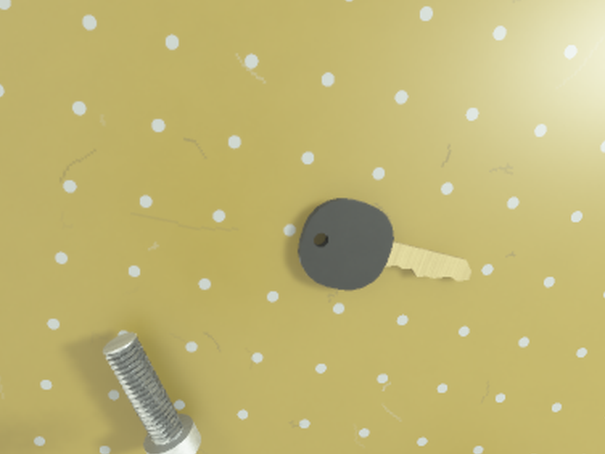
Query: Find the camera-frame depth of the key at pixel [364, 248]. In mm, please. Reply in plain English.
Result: About 127mm from the camera.
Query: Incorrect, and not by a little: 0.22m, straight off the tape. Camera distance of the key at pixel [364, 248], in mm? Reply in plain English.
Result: The camera is 220mm from the key at pixel [364, 248].
